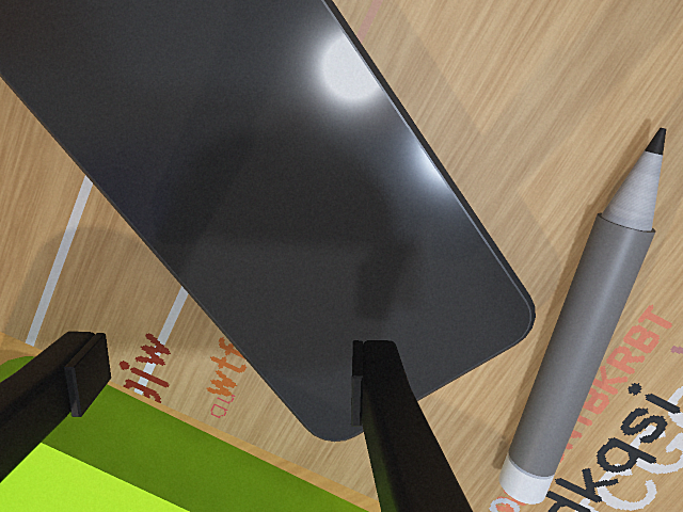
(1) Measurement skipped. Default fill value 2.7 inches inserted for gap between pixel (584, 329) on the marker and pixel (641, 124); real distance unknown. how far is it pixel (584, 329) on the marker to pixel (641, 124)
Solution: 2.1 inches
